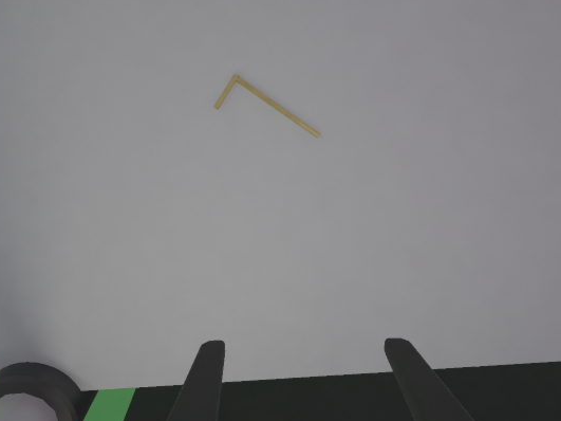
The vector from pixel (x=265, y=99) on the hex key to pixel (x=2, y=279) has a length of 25.9 centimetres.
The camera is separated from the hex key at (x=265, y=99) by 28.8 centimetres.
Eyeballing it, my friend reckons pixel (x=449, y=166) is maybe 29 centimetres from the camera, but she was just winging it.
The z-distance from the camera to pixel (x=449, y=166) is 31.5 centimetres.
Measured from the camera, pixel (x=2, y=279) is 32.1 centimetres away.
